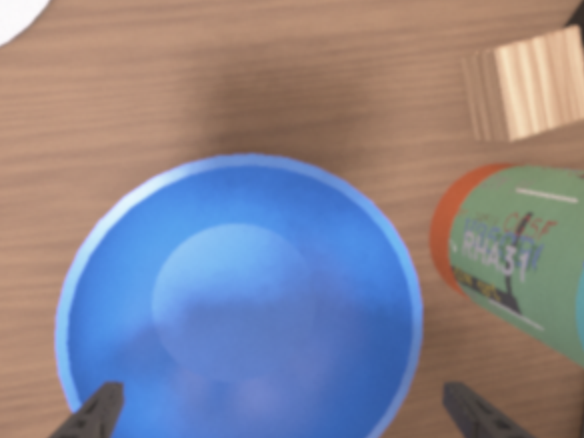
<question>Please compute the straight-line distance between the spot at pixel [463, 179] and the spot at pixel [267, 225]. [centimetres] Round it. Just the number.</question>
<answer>8</answer>
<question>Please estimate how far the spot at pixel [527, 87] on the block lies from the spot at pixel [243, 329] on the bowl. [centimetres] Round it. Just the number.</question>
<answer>13</answer>
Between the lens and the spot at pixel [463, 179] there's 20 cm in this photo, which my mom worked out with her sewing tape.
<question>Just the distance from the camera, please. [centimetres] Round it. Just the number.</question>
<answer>20</answer>
